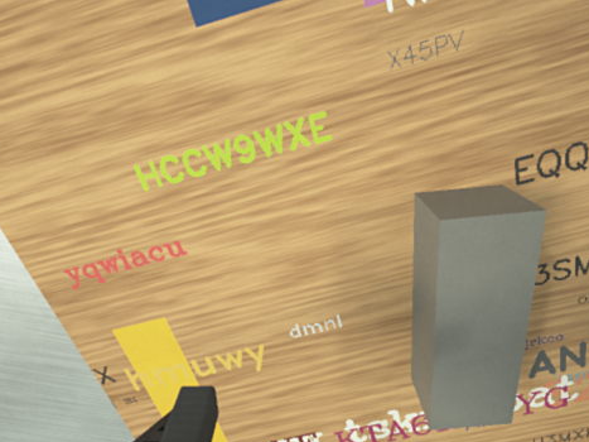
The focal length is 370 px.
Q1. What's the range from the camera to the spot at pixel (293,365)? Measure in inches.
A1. Approximately 6.4 inches

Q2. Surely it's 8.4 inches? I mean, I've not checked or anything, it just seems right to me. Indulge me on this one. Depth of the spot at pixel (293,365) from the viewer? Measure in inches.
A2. Approximately 6.4 inches

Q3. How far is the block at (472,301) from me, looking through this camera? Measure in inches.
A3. Approximately 4.7 inches

